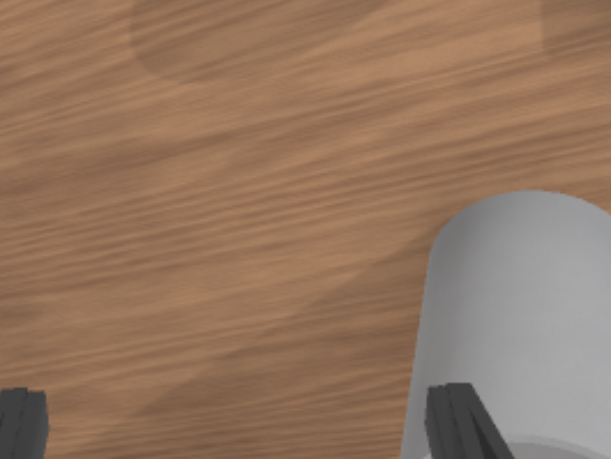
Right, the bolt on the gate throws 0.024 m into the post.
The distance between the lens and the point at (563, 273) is 0.354 m.
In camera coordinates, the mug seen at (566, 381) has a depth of 0.319 m.
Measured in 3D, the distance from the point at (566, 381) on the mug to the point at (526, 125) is 0.092 m.
